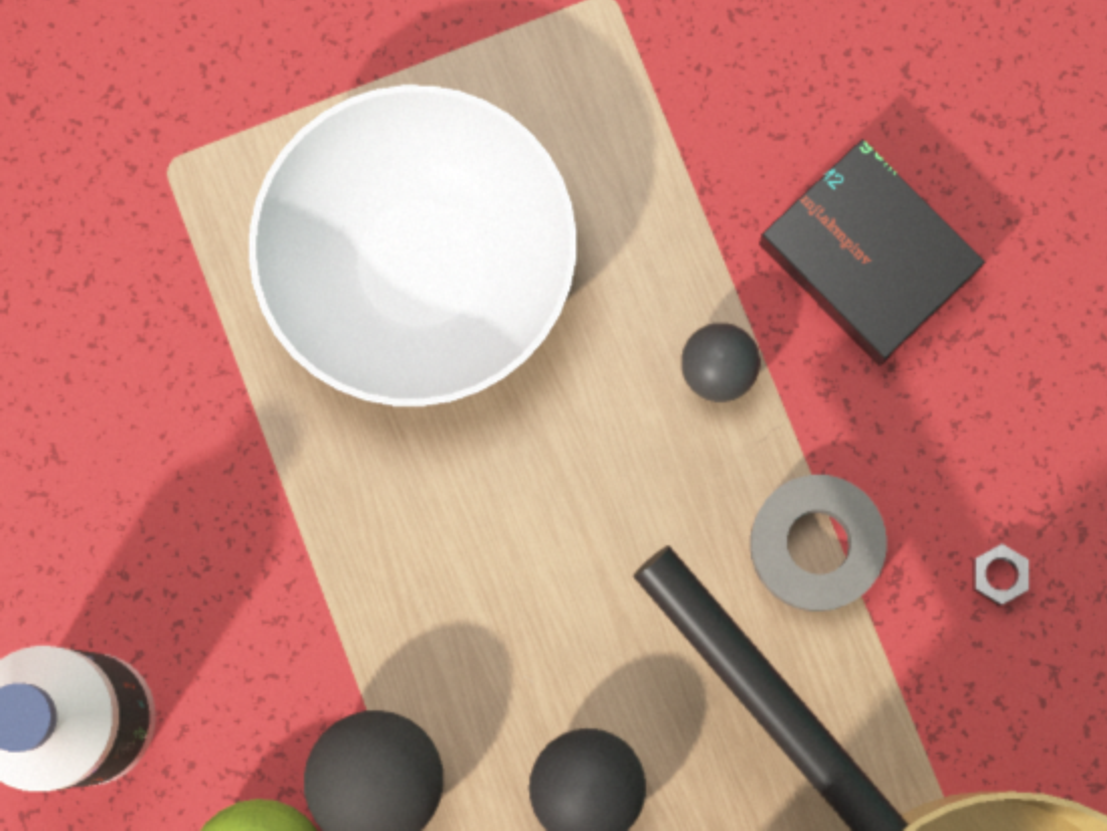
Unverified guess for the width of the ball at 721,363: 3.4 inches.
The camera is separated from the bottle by 41.4 inches.
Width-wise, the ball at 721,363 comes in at 1.5 inches.
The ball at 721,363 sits 45.5 inches from the camera.
